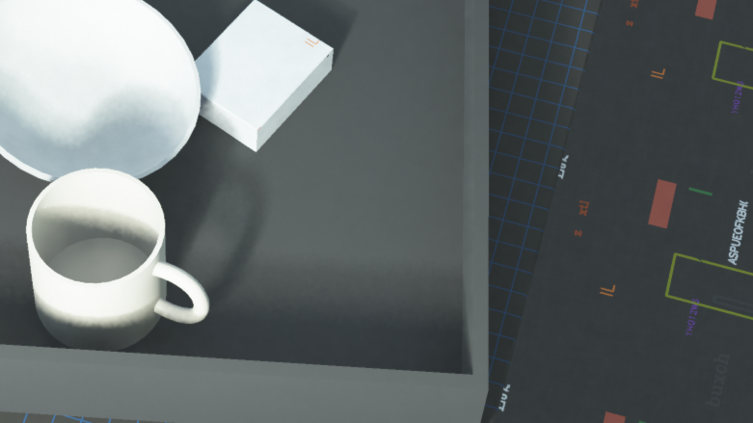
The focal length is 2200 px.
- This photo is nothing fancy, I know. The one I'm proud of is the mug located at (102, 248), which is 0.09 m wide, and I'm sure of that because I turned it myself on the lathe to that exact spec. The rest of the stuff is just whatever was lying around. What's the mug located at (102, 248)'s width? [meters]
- 0.09 m
